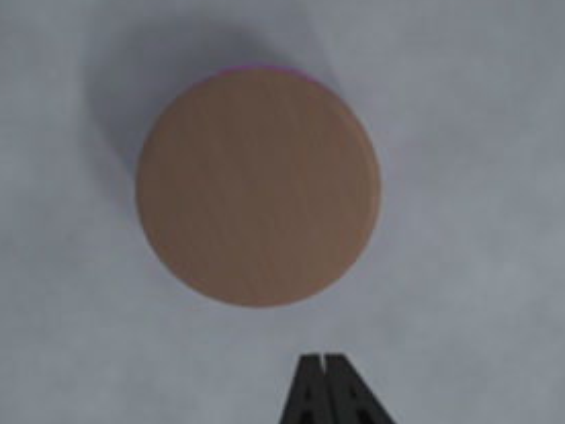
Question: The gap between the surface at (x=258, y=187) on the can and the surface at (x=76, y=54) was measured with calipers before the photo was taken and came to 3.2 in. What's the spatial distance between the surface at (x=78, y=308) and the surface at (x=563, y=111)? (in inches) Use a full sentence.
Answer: The direct distance between the surface at (x=78, y=308) and the surface at (x=563, y=111) works out to 7.6 in.

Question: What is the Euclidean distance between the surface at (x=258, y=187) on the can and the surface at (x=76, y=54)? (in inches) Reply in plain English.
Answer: Straight-line distance, the surface at (x=258, y=187) on the can to the surface at (x=76, y=54): 3.2 in.

